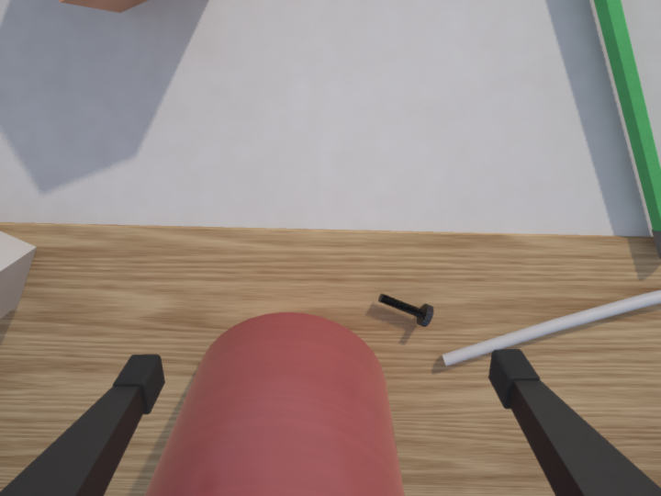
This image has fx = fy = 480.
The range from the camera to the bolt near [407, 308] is 201 millimetres.
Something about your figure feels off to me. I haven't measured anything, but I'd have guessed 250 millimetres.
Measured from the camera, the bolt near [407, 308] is 201 millimetres away.
